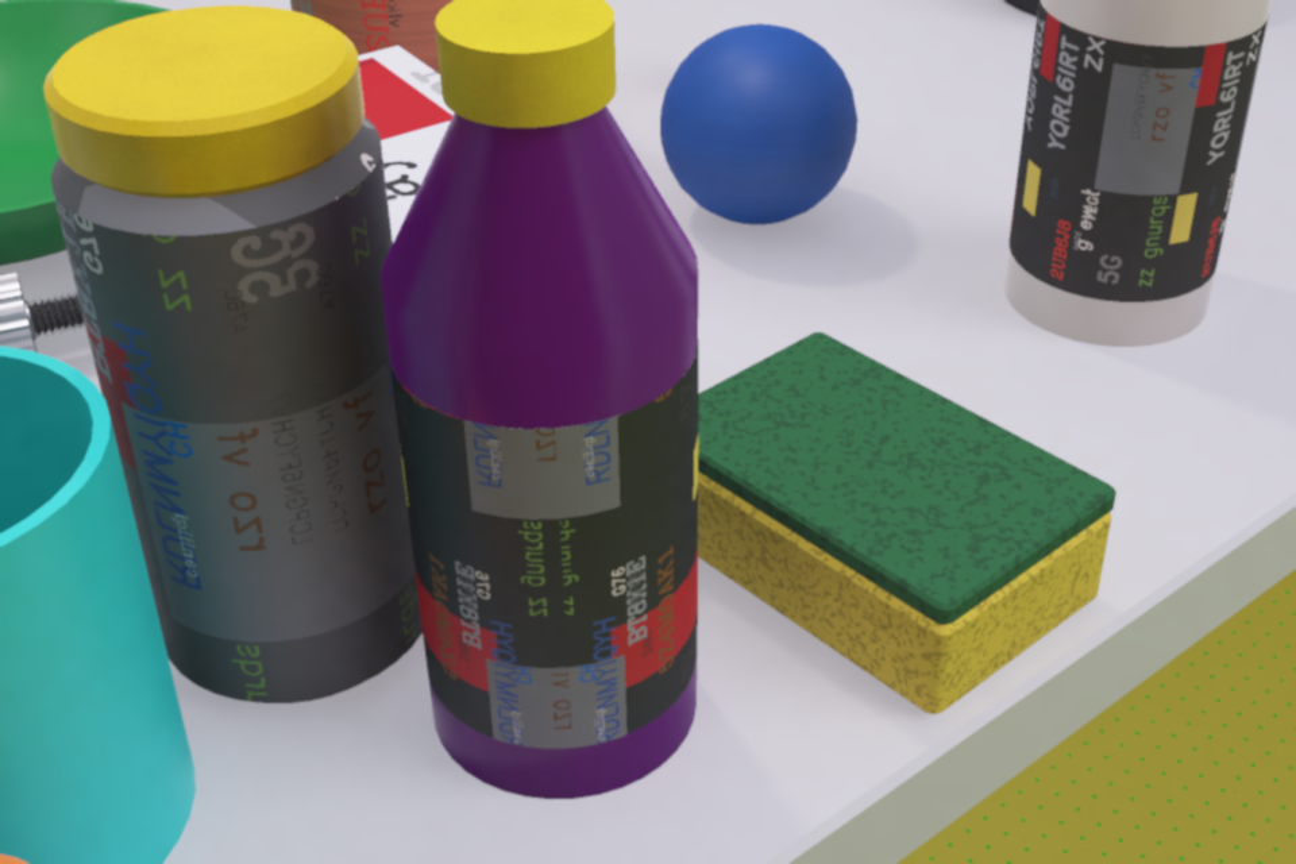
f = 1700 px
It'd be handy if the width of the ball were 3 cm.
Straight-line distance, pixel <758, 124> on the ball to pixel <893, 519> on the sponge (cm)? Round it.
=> 18
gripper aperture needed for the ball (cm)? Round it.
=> 6
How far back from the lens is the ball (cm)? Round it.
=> 51
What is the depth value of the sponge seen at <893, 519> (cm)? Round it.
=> 37
